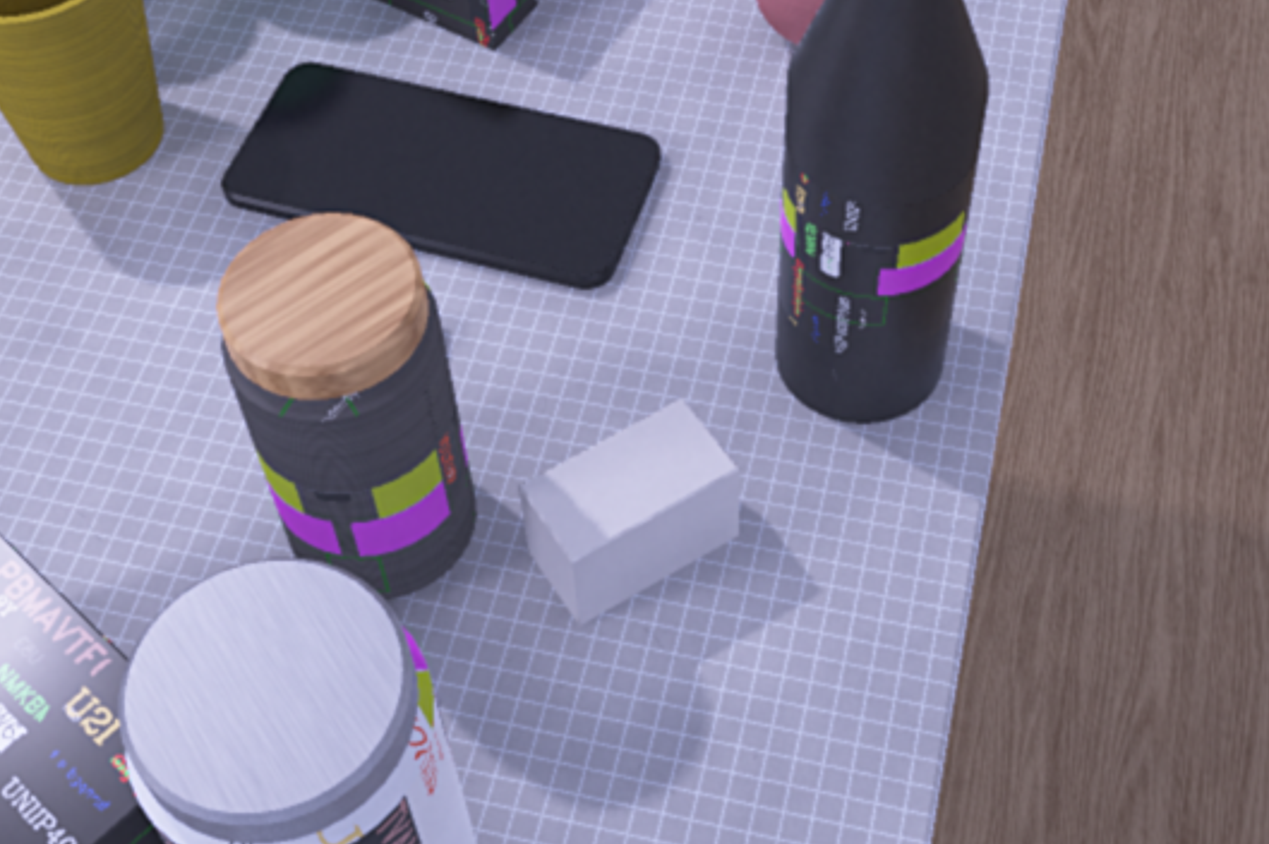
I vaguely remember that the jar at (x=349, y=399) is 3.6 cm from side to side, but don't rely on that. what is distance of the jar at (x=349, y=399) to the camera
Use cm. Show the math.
Real size ≈ 6.1 cm
Opposite edges: (252, 439), (450, 373)
Size in the image = √((450 − 252)² + (439 − 373)²) = 209 px
Focal length ≈ 1860 px
Distance from the camera = focal length × real size / size in the image = 1860 × 6.1 / 209 = 54.3 cm
